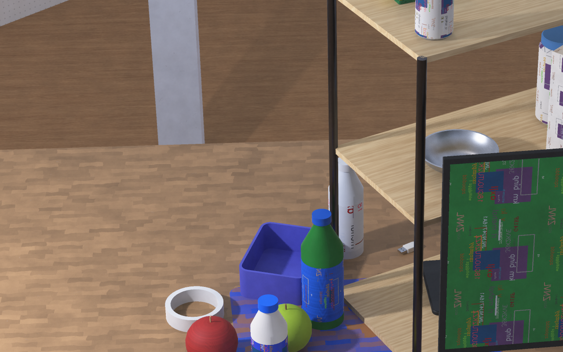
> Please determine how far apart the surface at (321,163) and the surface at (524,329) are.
About 77 centimetres
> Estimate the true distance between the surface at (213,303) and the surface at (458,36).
About 67 centimetres
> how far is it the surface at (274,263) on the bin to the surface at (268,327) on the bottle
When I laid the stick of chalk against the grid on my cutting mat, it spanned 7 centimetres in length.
About 35 centimetres
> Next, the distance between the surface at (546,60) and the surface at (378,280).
About 46 centimetres
